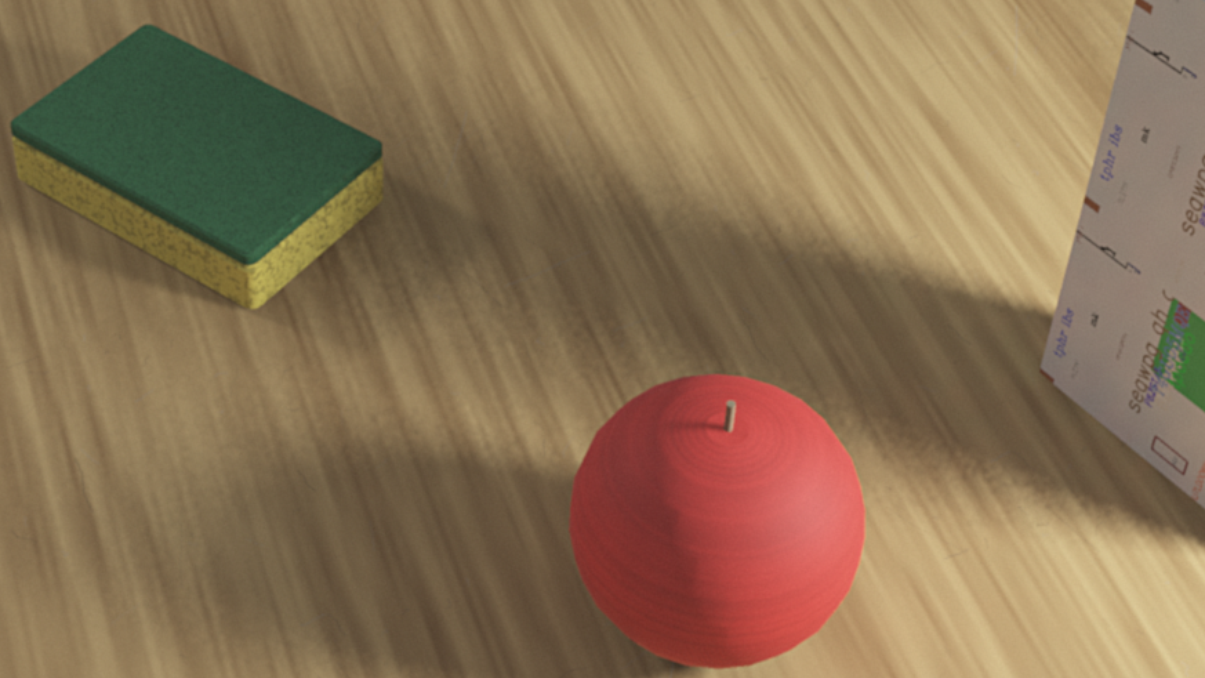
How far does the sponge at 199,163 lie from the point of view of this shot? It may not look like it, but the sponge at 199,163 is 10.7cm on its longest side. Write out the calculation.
Actual span ≈ 10.7 cm (from the question)
Edge pixels: (64, 83), (337, 238)
Apparent span = √((337 − 64)² + (238 − 83)²) = 314 px
Focal length ≈ 2350 px
Distance = focal length × actual span ÷ apparent span = 2350 × 10.7 ÷ 314 = 80.1 cm
